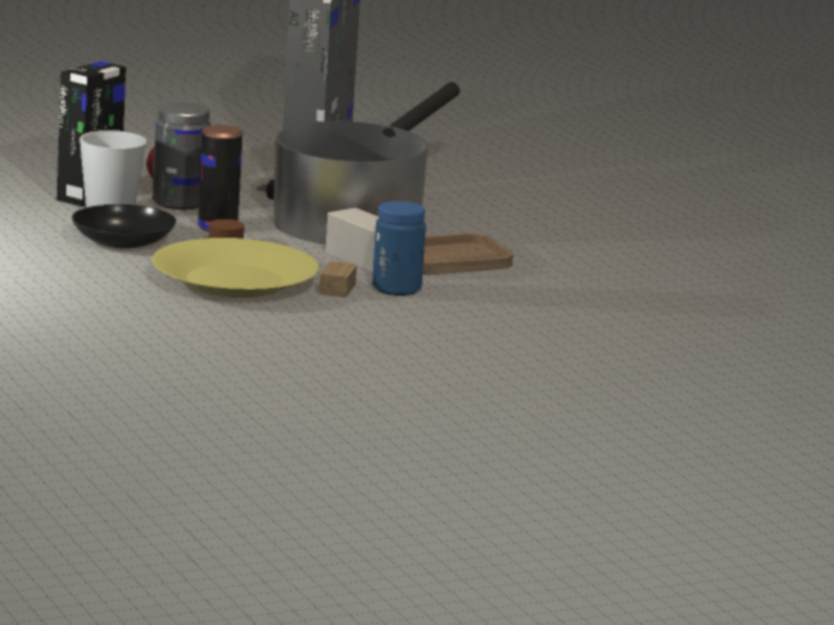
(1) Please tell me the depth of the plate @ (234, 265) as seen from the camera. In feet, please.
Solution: About 13.8ft
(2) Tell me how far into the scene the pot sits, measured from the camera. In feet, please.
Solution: About 14.1ft
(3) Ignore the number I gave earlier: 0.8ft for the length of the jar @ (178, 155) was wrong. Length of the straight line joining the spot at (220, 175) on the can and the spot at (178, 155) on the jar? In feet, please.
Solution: About 0.4ft
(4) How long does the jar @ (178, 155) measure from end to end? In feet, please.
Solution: About 0.5ft
